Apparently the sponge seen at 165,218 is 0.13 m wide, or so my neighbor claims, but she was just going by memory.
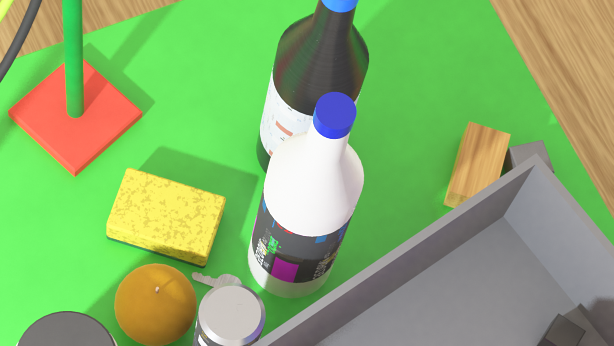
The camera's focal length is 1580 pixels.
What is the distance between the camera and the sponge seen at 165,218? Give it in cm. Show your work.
Actual size ~ 6.6 cm
Edge pixels: (154, 253), (176, 182)
Size in the image = sqrt((176 - 154)**2 + (253 - 182)**2) = 74 px
Depth = focal length * actual size / size in the image = 1580 * 6.6 / 74 = 140.9 cm
